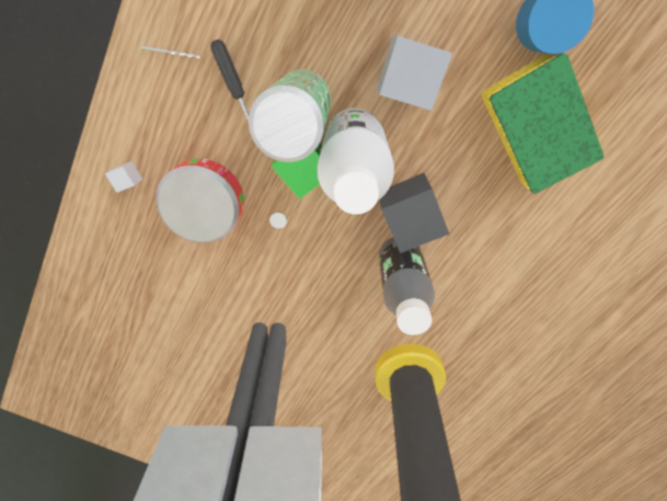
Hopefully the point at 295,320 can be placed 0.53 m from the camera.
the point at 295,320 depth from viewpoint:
0.55 m
